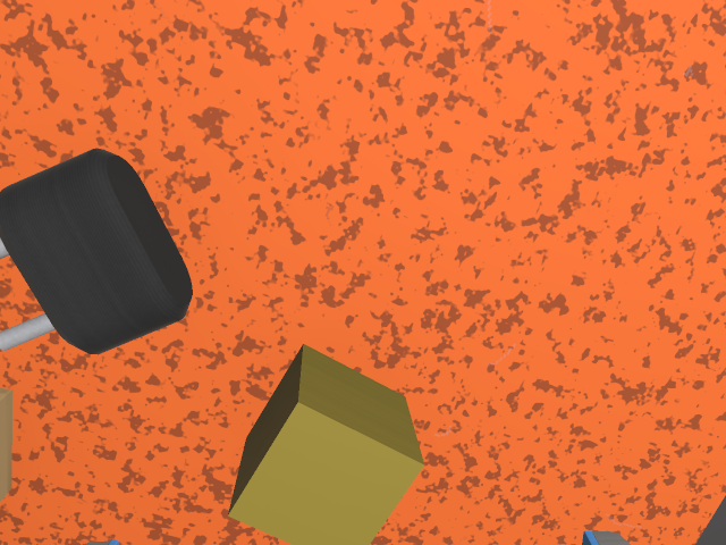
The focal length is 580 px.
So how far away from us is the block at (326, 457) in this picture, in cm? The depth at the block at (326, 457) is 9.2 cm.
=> 9.2 cm
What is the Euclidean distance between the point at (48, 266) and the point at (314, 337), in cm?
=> 4.7 cm
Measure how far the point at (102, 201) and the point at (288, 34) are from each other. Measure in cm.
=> 4 cm
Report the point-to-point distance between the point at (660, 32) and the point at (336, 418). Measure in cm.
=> 8.5 cm
